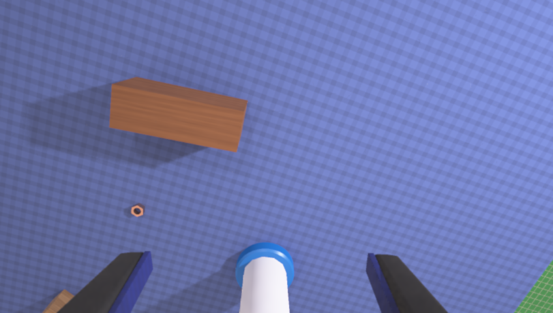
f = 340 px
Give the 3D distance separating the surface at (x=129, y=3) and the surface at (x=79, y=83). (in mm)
122
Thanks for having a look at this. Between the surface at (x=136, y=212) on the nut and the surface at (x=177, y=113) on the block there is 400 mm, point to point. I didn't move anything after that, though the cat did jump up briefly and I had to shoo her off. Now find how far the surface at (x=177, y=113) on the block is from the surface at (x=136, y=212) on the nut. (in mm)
400
